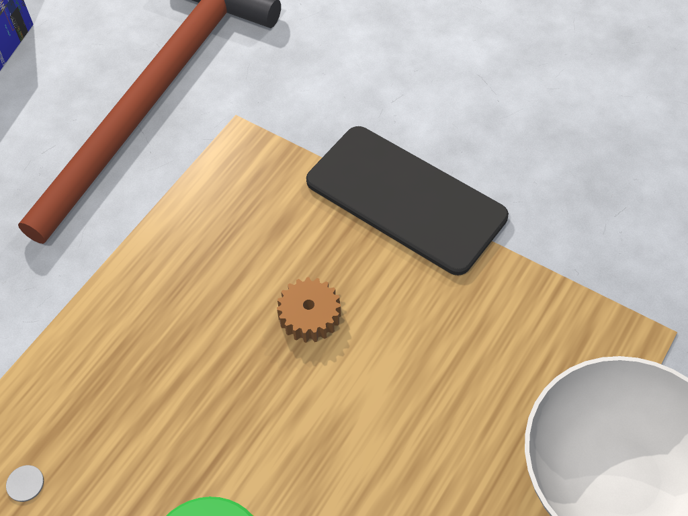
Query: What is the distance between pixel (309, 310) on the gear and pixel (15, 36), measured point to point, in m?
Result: 0.399 metres
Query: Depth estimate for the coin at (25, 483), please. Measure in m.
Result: 0.649 metres
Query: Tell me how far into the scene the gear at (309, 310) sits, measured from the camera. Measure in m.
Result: 0.701 metres
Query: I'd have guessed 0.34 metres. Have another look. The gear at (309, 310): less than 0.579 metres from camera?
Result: No
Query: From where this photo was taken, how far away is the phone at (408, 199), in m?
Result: 0.761 metres
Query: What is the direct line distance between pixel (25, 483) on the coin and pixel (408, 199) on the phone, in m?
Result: 0.354 metres
